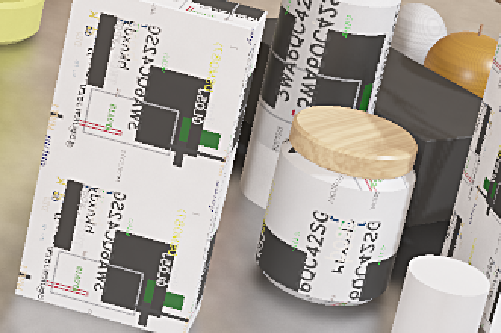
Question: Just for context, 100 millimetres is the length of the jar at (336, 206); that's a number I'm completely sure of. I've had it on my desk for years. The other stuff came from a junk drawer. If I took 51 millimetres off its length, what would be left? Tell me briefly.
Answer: It works out to 49 millimetres.

